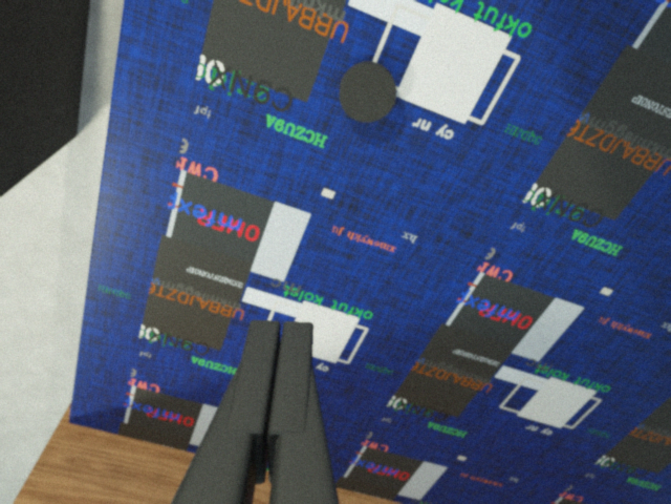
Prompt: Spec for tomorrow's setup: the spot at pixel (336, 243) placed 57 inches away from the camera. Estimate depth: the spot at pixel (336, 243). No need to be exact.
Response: 19 inches

